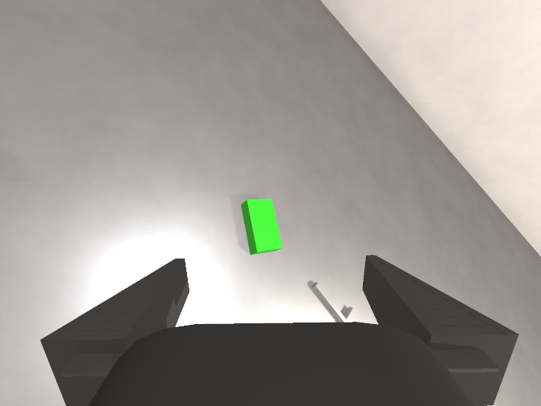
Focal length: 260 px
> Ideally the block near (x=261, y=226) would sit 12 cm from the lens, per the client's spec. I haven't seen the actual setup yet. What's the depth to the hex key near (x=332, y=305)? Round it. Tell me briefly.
The z-distance from the camera to the hex key near (x=332, y=305) is 28 cm.
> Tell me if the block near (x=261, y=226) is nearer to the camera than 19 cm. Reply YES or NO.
NO
